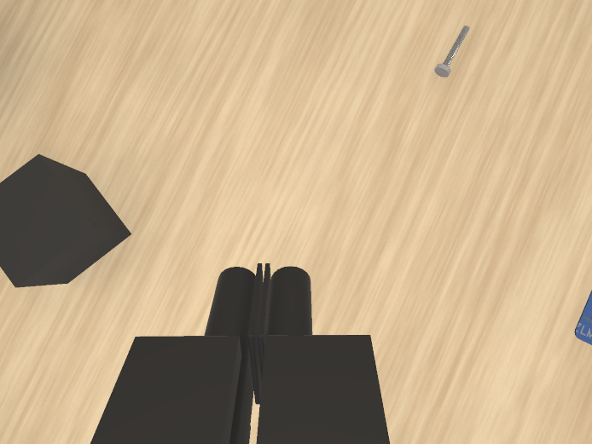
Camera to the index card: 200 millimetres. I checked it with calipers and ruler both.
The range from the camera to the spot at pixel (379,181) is 200 millimetres.
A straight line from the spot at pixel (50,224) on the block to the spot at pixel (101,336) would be 60 millimetres long.
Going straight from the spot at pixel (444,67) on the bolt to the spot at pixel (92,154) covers 168 millimetres.
